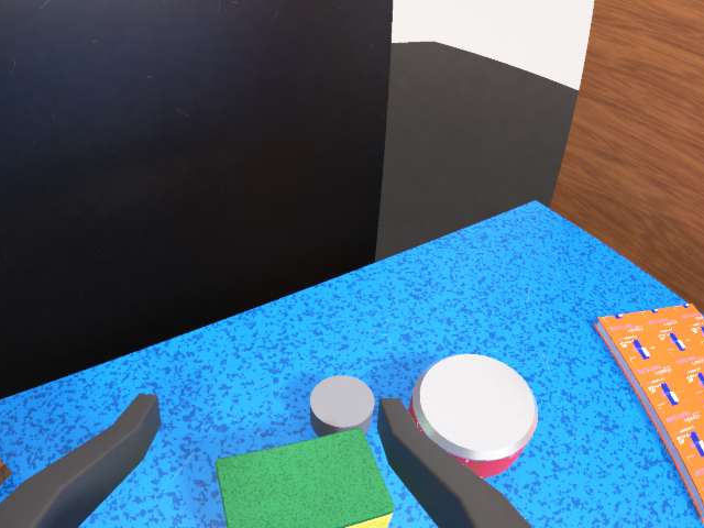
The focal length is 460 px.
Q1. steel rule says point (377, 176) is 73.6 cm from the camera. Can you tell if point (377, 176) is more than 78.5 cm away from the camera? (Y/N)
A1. N

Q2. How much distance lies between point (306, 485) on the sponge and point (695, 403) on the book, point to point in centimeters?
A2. 27.6 cm

